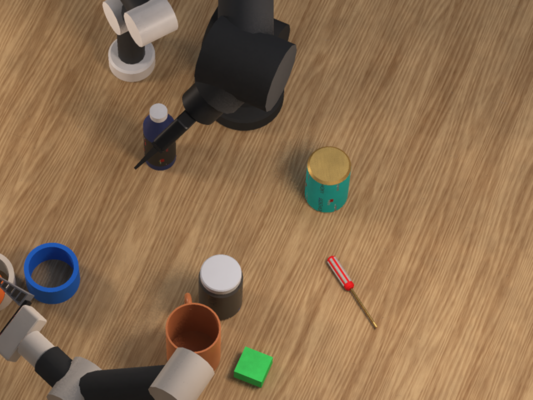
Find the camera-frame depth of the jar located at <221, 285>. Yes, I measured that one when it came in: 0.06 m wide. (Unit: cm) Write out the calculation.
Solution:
True size ≈ 6.0 cm (as stated)
Edges: (199, 287), (242, 287)
Size in the image = 242 − 199 = 43 px
Focal length ≈ 2120 px
Depth = focal length × true size ÷ size in the image = 2120 × 6.0 ÷ 43 = 295.8 cm
